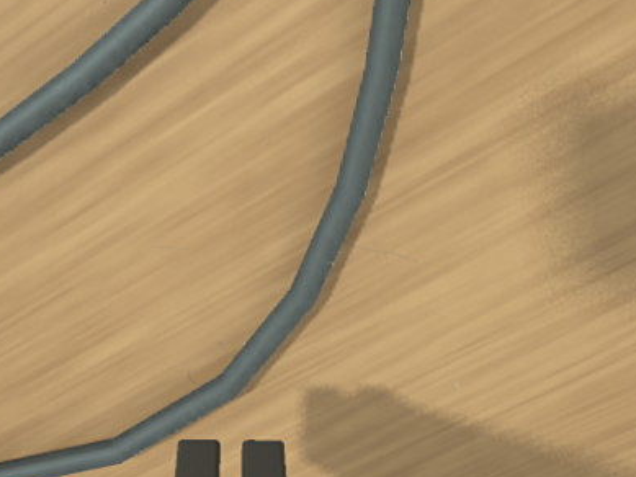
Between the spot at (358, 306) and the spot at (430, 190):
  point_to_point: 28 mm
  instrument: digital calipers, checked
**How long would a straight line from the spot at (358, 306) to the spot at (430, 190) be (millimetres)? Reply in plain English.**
I get 28 mm.

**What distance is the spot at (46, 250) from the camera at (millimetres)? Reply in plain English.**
136 mm.

